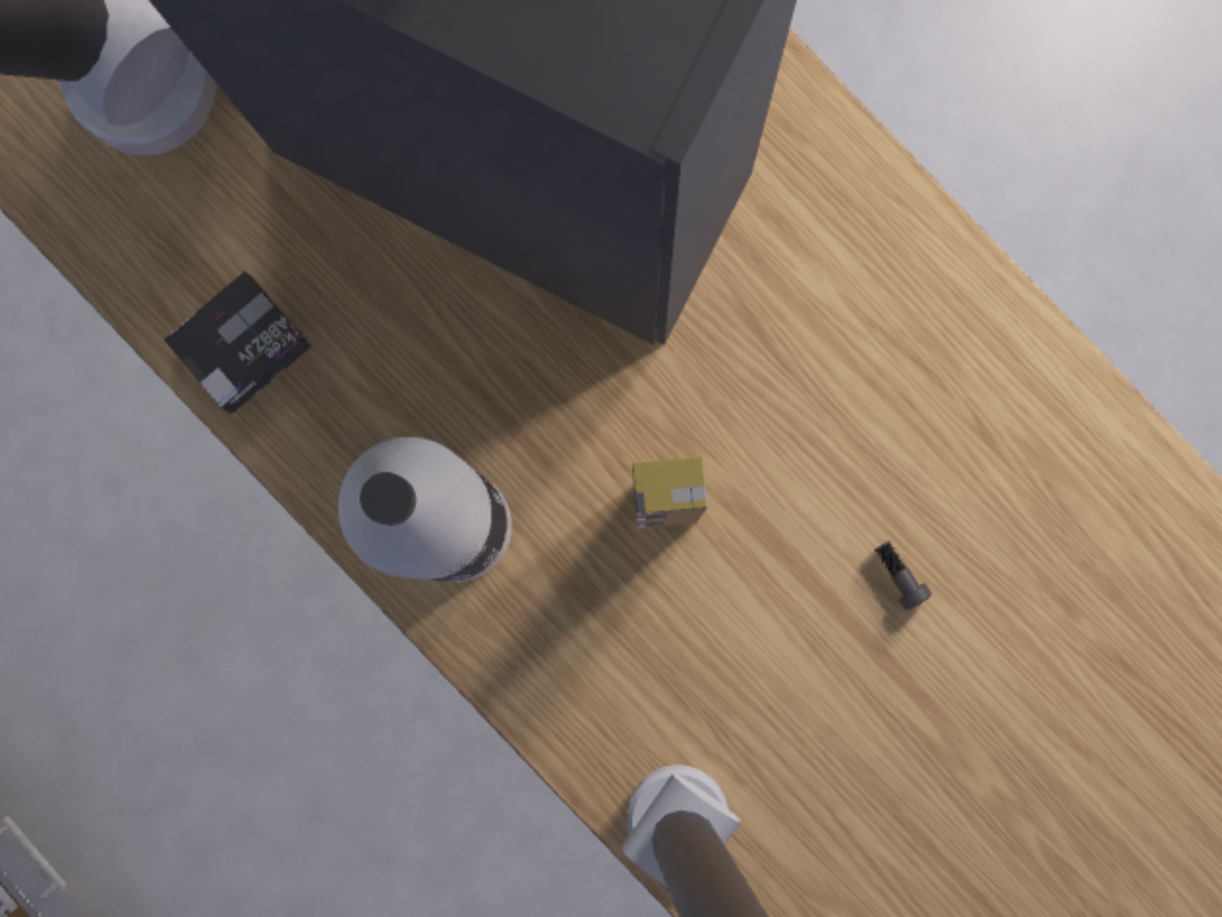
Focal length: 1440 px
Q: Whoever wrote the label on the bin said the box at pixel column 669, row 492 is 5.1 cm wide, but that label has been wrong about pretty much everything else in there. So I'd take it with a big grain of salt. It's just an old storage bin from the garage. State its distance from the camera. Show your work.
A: True size ≈ 4.6 cm
Edges: (634, 495), (703, 489)
Size in the image = √((703 − 634)² + (495 − 489)²) = 69 px
Depth = focal length × true size / size in the image = 1440 × 4.6 / 69 = 96.0 cm
